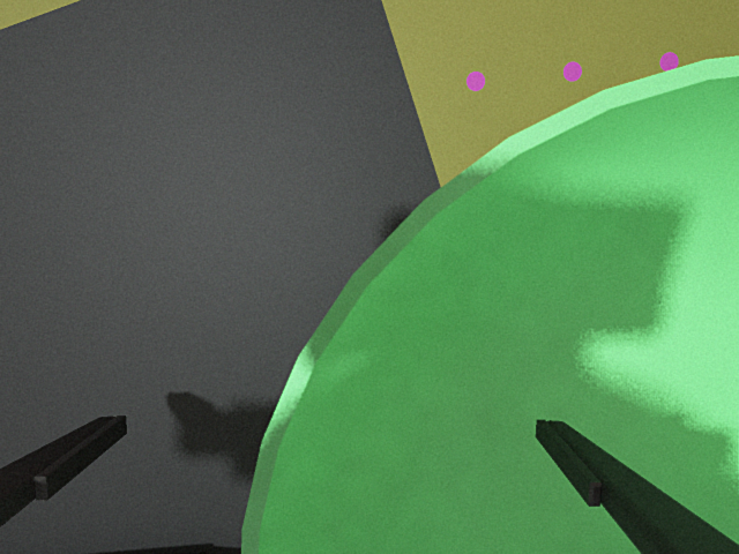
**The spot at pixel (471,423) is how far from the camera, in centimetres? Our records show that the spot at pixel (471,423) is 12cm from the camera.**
12cm.

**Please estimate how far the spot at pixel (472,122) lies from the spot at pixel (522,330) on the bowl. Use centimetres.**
Roughly 6cm.

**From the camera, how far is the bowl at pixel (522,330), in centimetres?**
Roughly 11.7cm.

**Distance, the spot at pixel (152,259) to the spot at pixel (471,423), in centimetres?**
Roughly 10.4cm.

